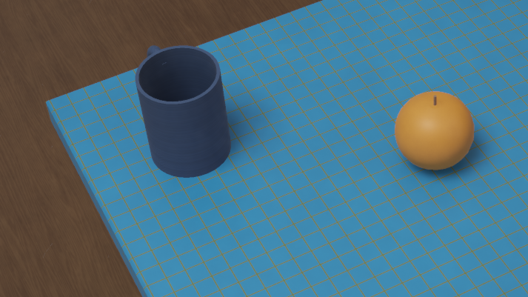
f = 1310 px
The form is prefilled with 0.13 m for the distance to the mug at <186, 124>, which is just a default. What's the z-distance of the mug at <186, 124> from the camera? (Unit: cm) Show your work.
True size ≈ 6.9 cm
Edge pixels: (143, 115), (224, 103)
Apparent size = √((224 − 143)² + (115 − 103)²) = 82 px
Distance = focal length × true size / apparent size = 1310 × 6.9 / 82 = 110.2 cm
